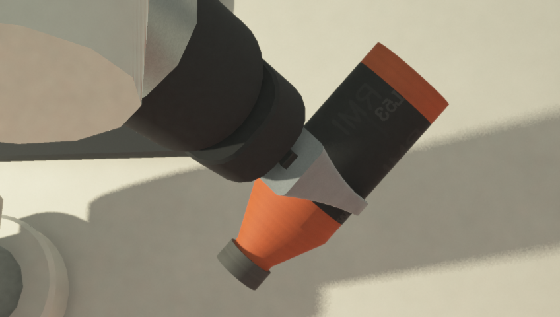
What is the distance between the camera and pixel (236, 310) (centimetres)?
93.5 centimetres

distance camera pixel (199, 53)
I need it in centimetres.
45 centimetres

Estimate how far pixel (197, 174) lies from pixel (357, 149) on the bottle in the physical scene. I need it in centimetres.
37.2 centimetres

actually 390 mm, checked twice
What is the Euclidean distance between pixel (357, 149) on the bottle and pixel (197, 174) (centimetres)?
39 centimetres

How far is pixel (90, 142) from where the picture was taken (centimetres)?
105.3 centimetres

